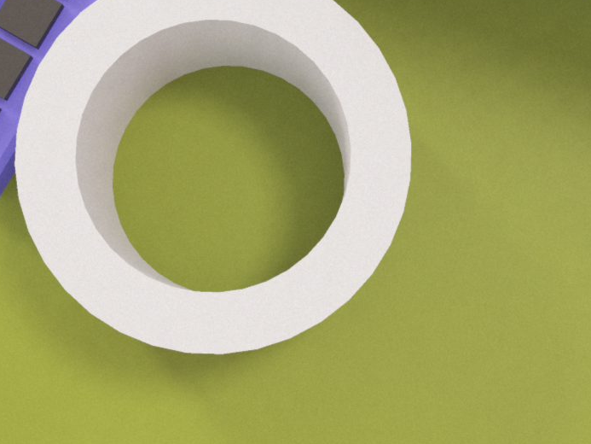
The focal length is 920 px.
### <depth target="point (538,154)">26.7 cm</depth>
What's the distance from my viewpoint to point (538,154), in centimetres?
26.7 cm

